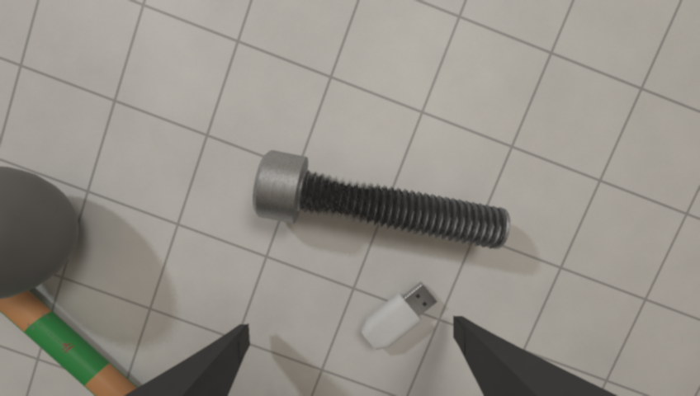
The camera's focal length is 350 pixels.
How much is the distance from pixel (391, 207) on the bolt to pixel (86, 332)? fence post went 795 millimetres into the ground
about 173 millimetres
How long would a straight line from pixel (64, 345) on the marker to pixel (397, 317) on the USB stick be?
about 164 millimetres
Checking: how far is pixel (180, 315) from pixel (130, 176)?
about 75 millimetres
